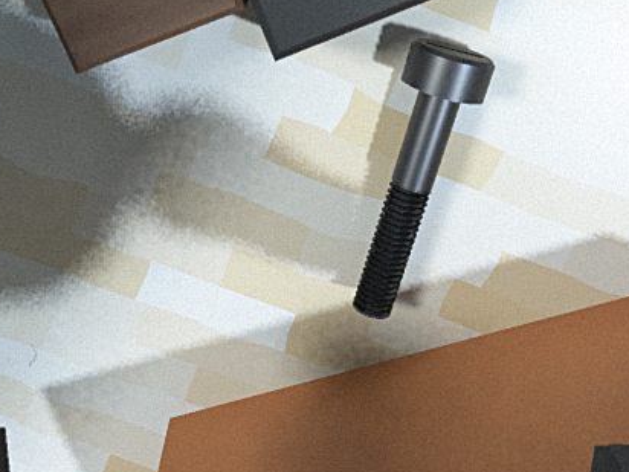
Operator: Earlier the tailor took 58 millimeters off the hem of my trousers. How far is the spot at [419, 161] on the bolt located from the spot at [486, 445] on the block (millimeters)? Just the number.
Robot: 50
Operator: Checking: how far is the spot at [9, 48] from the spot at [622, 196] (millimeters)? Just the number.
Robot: 119
